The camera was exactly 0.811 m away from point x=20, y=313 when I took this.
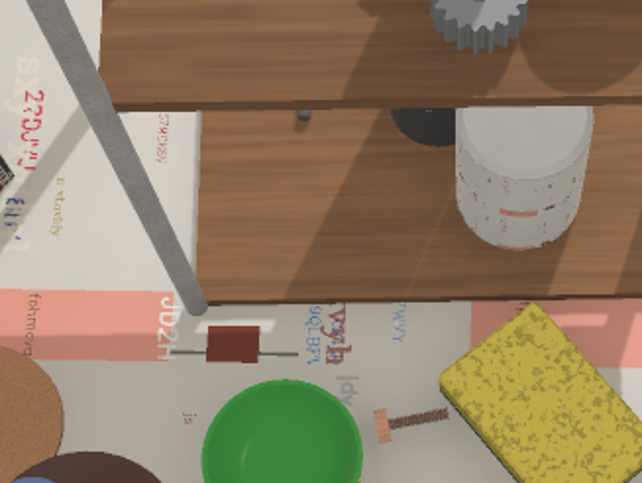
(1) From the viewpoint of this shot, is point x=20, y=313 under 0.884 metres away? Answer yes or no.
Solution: yes
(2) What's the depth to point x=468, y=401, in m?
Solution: 0.751 metres
